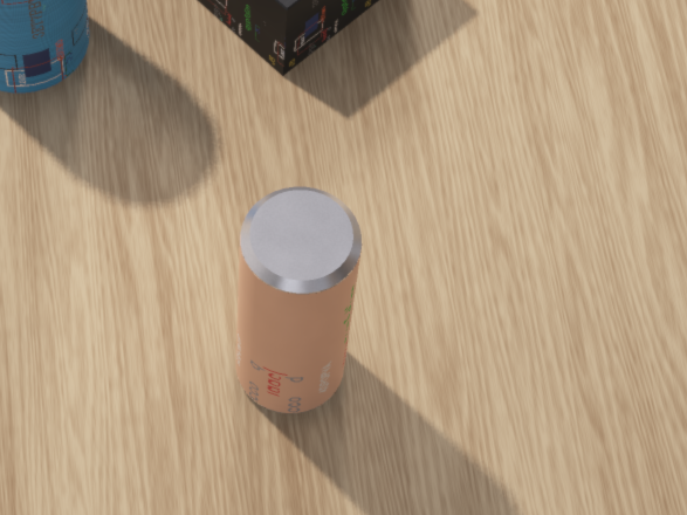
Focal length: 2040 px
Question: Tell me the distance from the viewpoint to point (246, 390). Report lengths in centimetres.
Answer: 98.6 centimetres

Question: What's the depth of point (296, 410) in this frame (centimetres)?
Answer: 98.2 centimetres

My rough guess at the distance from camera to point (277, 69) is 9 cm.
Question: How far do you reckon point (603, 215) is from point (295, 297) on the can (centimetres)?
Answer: 23.7 centimetres

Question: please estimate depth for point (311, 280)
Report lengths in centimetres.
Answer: 87.4 centimetres

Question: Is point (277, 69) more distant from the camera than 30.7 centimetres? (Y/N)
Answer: Y

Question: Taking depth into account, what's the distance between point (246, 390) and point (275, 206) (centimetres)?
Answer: 13 centimetres

